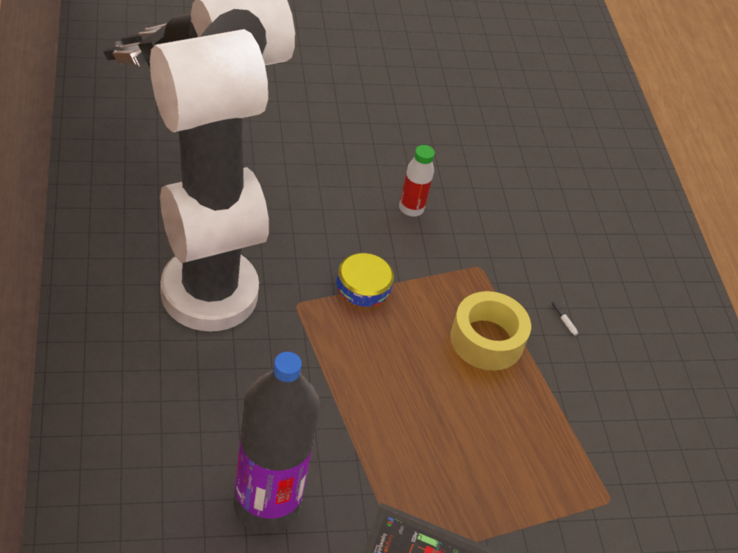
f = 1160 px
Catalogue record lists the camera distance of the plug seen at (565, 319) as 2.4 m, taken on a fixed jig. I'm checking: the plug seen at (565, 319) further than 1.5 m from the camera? yes
